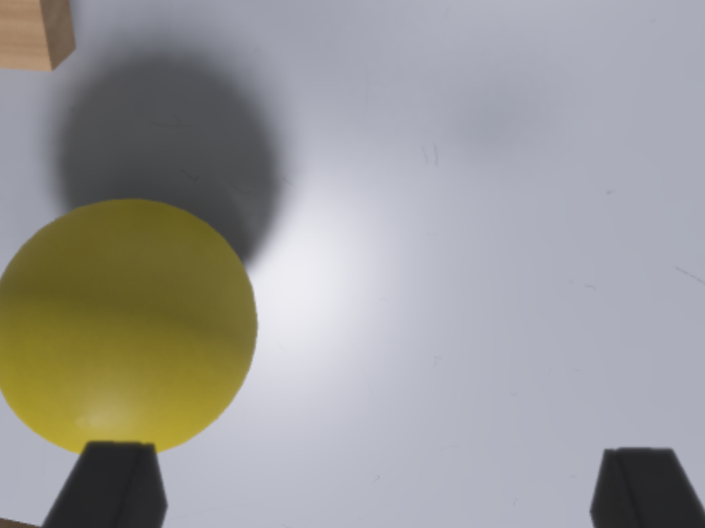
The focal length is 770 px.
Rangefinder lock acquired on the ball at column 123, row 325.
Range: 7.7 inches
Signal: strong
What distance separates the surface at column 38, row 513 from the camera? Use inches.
That's 13.8 inches.
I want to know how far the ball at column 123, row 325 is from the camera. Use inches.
7.7 inches from the camera.
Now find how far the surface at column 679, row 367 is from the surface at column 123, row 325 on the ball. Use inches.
Straight line: 7.7 inches.
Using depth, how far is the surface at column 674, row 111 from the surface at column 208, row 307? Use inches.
It comes to 5.7 inches.
